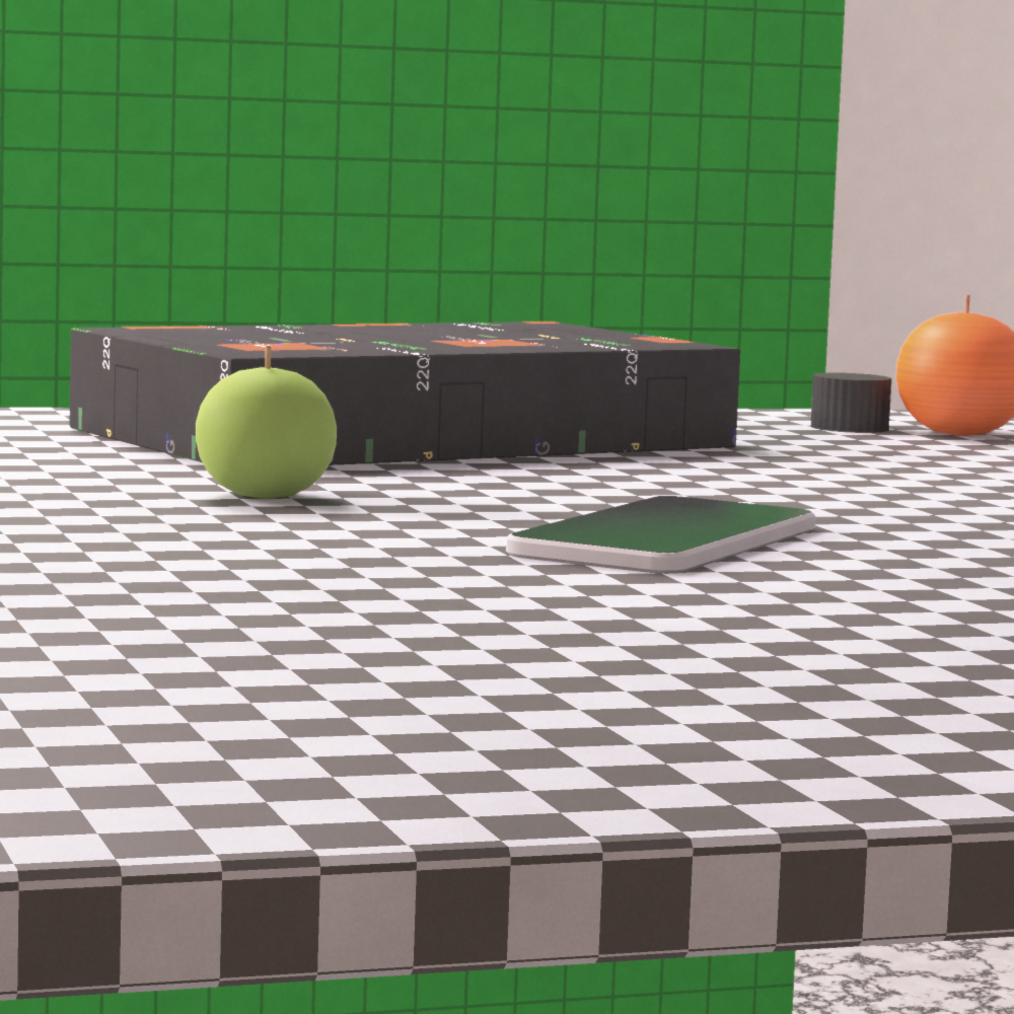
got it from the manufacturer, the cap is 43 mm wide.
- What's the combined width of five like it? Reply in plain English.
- Going by the figure you gave, it's 215 mm.
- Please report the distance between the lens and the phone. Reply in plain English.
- 1131 mm.
